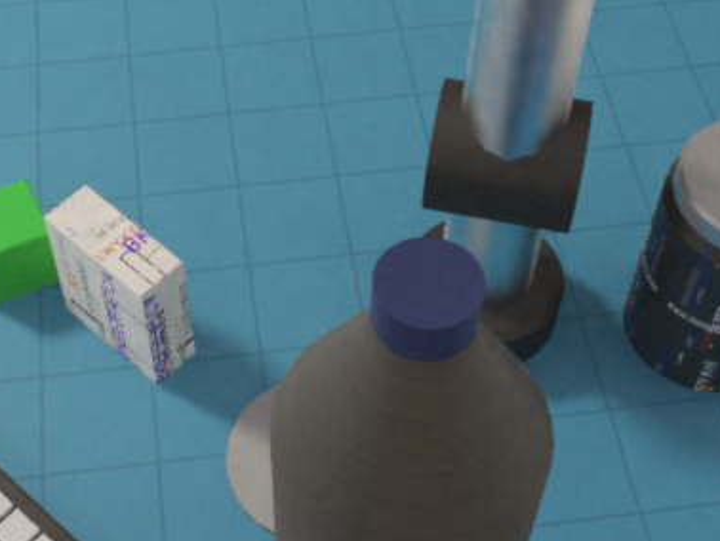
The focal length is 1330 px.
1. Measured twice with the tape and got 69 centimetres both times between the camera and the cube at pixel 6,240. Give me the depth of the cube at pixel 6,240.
69 centimetres
